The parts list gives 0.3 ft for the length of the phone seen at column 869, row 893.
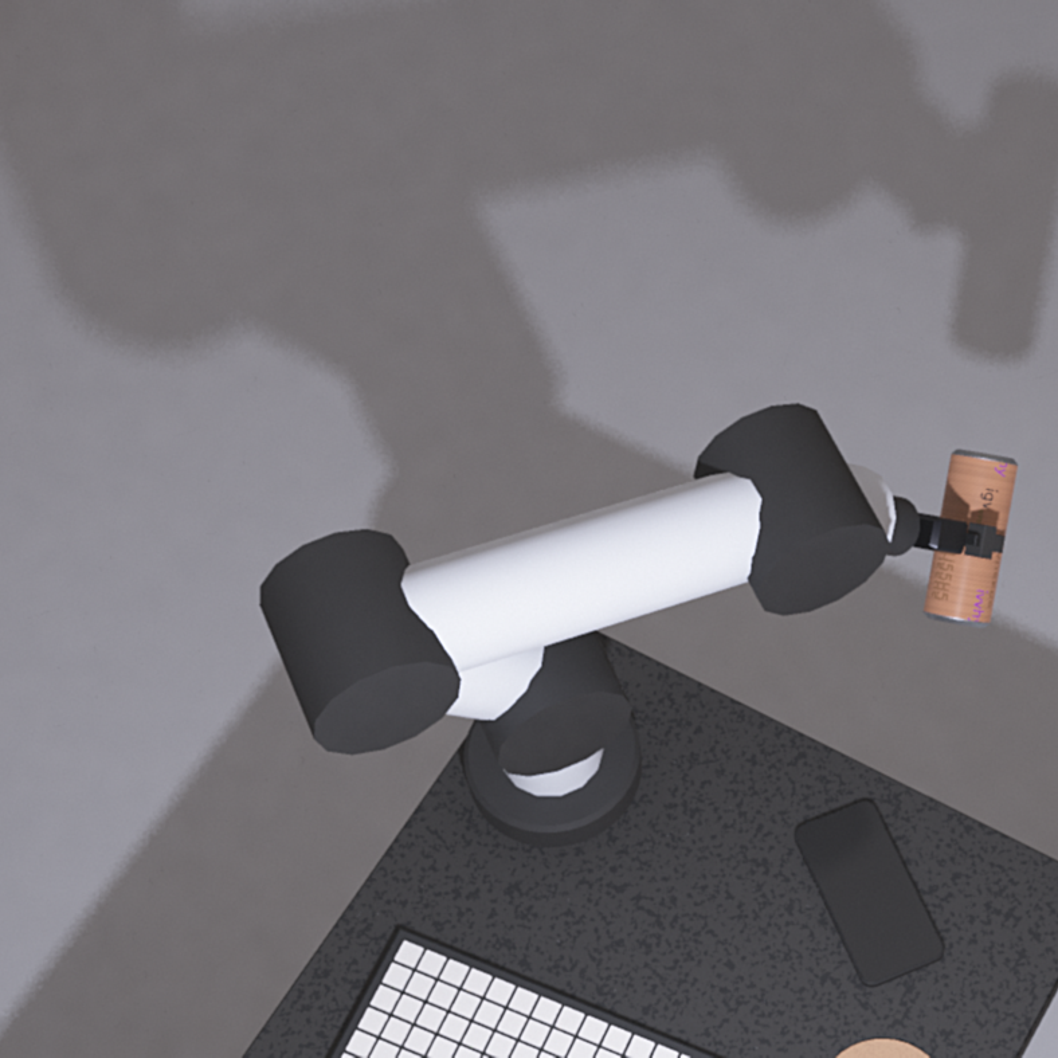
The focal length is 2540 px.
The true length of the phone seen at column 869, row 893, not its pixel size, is 0.3 ft.
